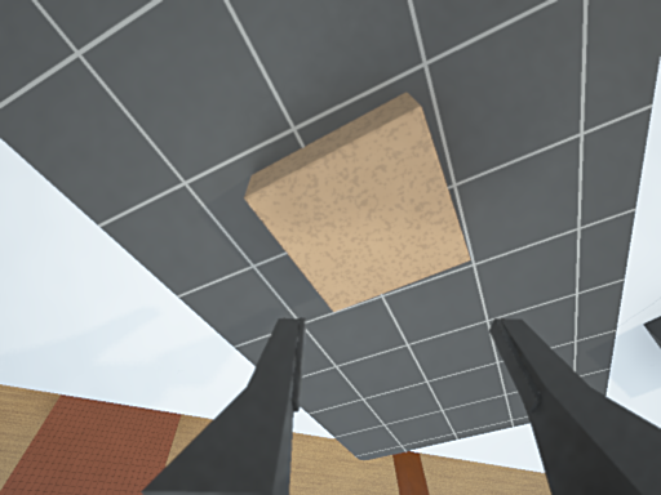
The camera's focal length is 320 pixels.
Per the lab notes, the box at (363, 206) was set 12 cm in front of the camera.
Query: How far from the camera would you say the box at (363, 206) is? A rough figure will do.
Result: 12 cm
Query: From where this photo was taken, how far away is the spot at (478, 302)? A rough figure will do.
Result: 19 cm
